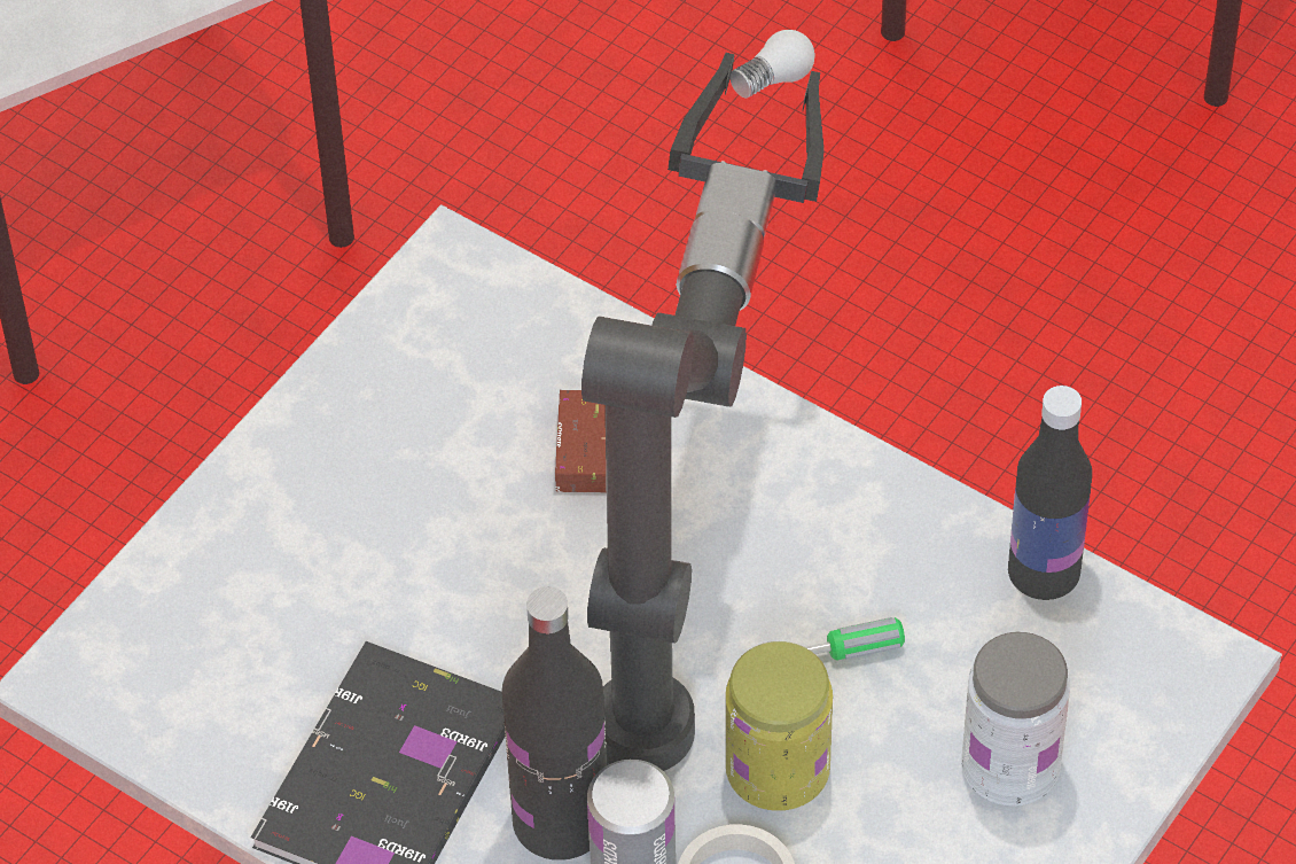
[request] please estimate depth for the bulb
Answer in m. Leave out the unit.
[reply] 3.33
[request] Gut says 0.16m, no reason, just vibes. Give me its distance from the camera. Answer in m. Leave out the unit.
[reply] 3.33
